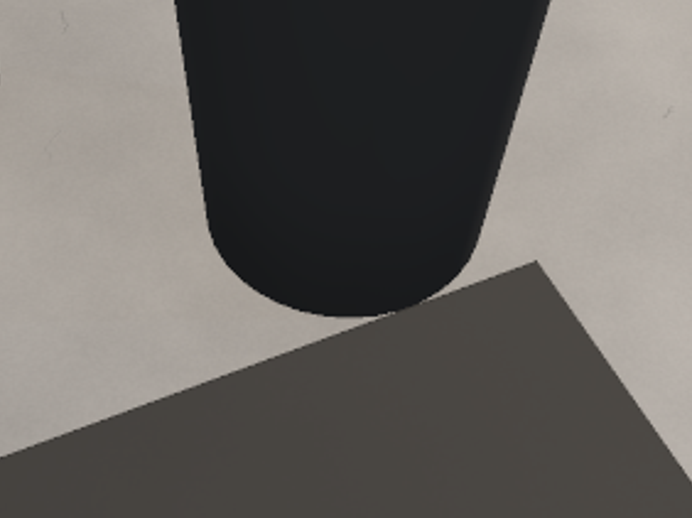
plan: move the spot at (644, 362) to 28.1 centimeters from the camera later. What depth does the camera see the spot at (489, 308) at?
26.2 centimeters
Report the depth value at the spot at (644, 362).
36.5 centimeters
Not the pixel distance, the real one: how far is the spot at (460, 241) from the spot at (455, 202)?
1.6 centimeters
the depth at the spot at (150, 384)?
35.7 centimeters
